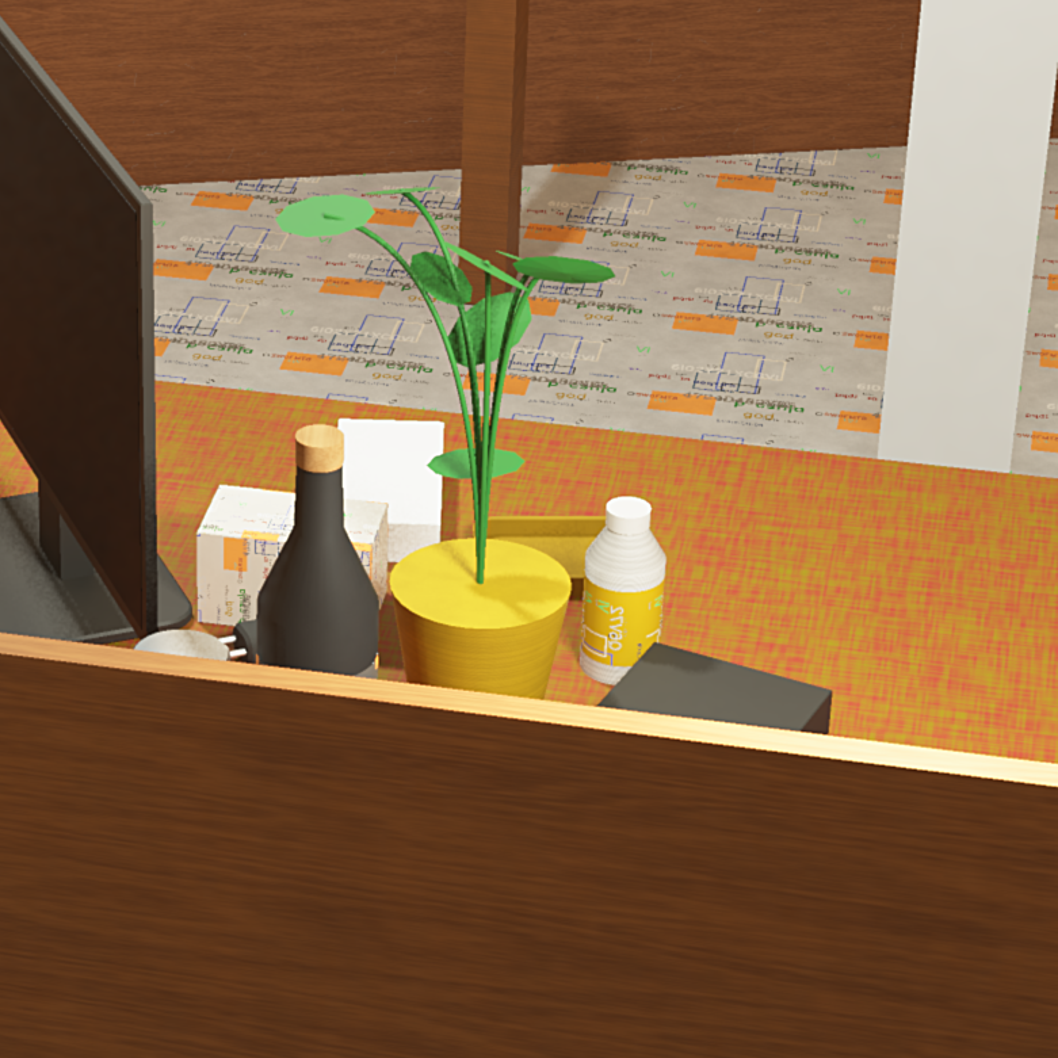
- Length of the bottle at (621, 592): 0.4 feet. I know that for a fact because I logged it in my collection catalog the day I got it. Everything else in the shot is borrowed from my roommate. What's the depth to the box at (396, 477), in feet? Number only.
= 8.3
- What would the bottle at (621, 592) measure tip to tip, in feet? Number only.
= 0.4
